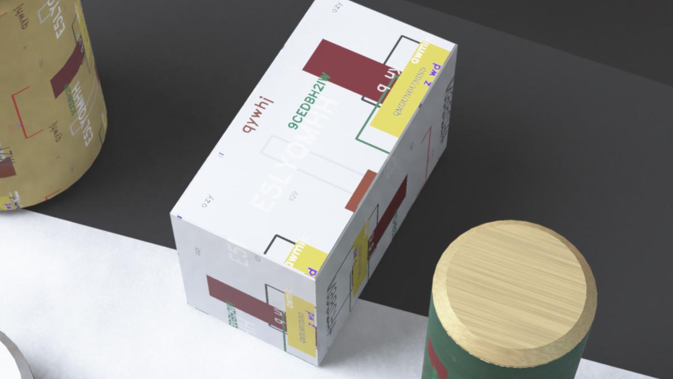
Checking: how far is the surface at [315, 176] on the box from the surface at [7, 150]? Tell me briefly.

roughly 13.2 centimeters

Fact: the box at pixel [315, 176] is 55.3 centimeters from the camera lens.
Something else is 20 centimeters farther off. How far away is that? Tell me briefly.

That would be 75.3 centimeters.

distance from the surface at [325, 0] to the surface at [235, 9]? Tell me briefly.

Straight line: 10.6 centimeters.

